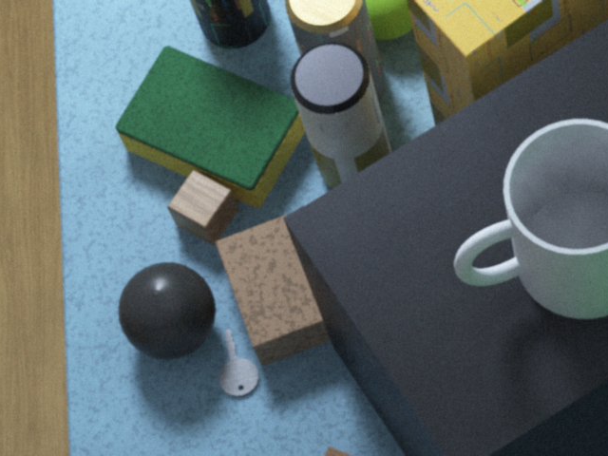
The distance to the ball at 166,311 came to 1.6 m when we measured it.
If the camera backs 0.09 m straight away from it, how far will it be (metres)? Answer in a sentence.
That comes to 1.69 m.
